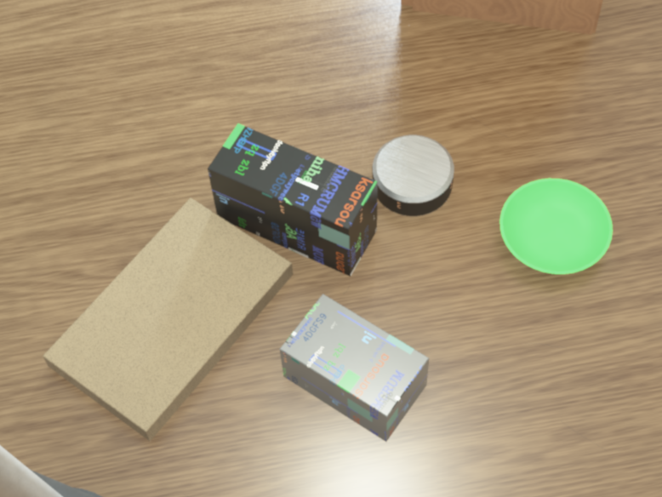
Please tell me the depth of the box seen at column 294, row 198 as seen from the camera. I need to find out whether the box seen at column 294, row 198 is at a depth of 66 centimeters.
The z-distance from the camera to the box seen at column 294, row 198 is 120.8 centimeters.

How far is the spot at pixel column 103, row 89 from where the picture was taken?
The range from the camera to the spot at pixel column 103, row 89 is 140 centimeters.

